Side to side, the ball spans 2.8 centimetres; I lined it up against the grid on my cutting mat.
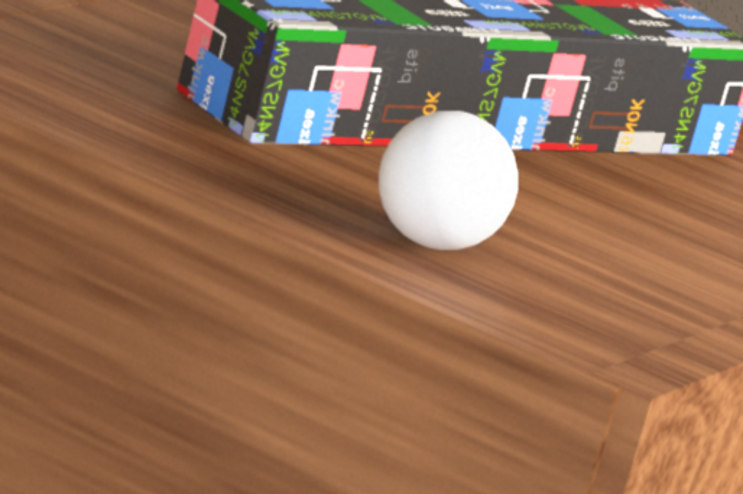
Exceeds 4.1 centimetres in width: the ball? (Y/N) N.
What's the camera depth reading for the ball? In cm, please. 77.9 centimetres.
